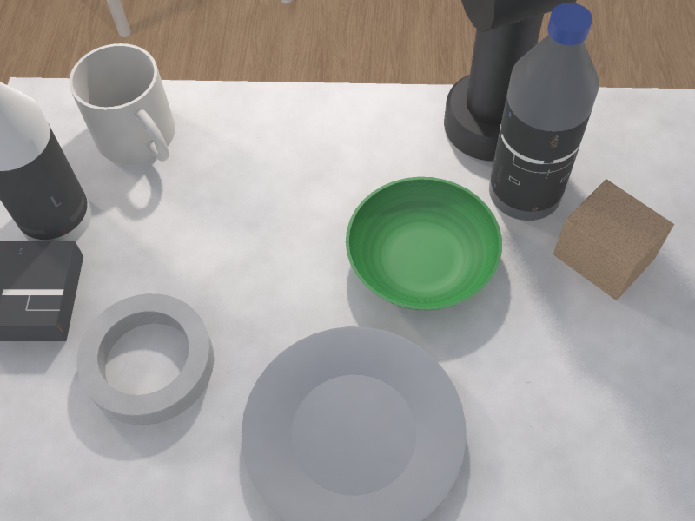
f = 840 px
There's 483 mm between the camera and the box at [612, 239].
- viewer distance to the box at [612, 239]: 483 mm
